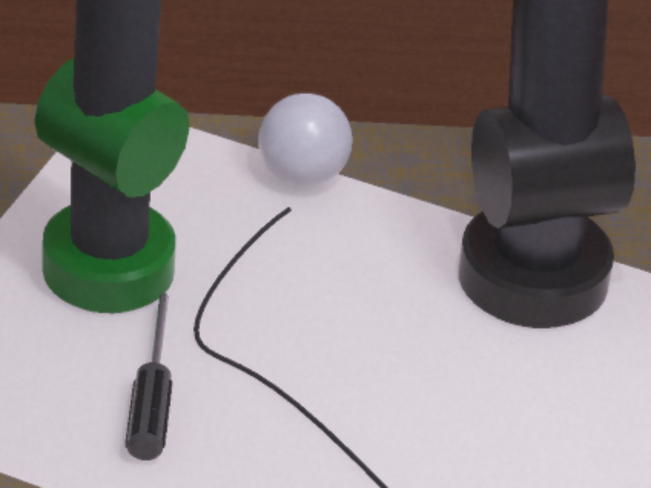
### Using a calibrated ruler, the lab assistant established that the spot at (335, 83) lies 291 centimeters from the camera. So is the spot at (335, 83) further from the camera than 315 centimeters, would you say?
no

